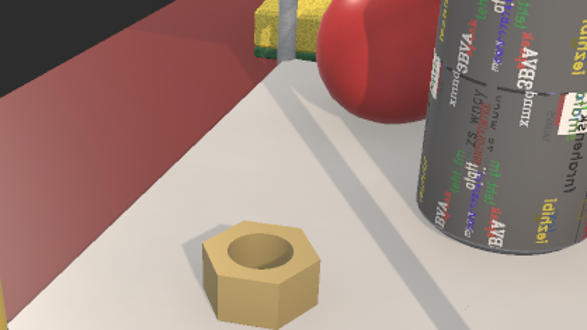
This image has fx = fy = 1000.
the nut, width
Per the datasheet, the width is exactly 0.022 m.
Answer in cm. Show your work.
Physical size = 2.2 cm (from the question)
No estimate is needed, so the answer is 2.2 cm.
